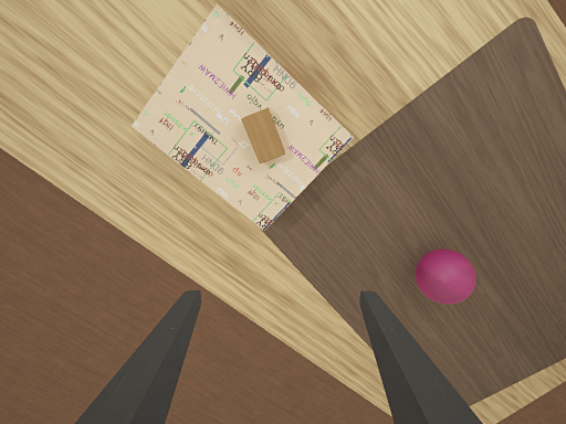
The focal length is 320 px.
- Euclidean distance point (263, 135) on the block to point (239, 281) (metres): 0.215
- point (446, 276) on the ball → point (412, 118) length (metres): 0.183
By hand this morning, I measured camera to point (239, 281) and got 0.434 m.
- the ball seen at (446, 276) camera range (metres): 0.364
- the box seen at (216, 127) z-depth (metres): 0.317
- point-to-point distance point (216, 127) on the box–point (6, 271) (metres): 1.503
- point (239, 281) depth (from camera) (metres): 0.434
